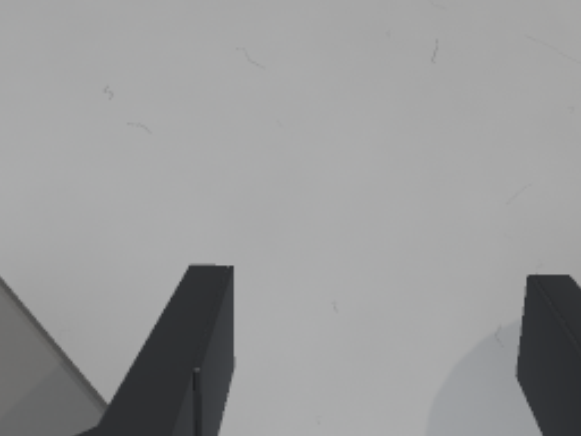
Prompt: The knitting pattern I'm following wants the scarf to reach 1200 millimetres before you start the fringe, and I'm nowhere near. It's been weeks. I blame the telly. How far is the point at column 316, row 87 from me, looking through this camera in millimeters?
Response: 261

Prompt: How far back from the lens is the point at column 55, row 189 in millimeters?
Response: 237

